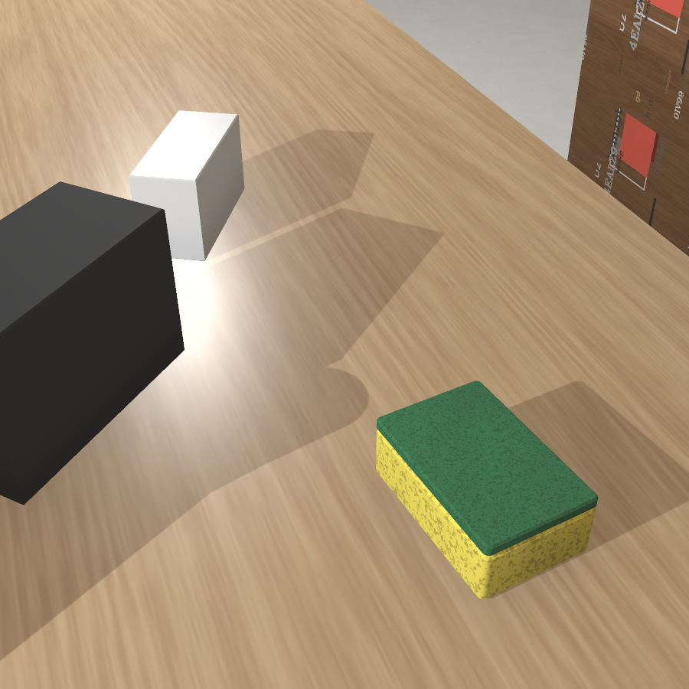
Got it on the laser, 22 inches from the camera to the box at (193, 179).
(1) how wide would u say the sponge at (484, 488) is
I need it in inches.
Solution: 2.5
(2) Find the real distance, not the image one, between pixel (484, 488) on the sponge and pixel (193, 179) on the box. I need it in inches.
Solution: 10.6
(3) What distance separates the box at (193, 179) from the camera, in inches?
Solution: 22
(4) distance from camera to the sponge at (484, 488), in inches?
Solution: 15.4
